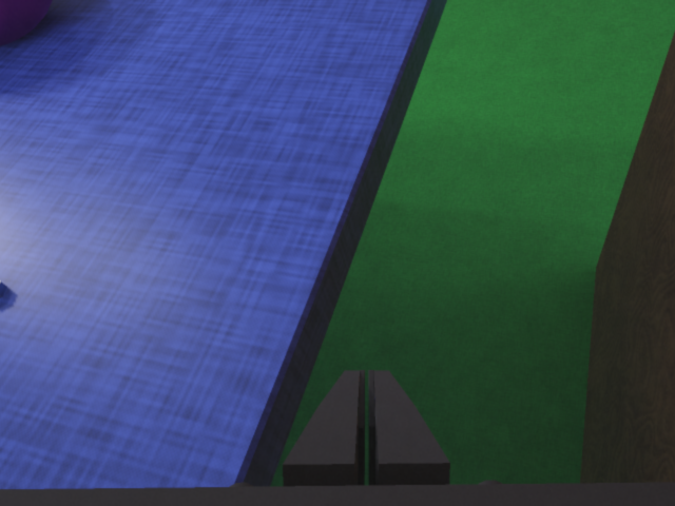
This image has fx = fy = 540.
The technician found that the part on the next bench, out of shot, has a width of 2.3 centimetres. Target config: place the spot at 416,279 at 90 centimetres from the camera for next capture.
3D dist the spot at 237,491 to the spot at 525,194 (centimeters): 112.8
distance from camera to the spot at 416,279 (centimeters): 104.5
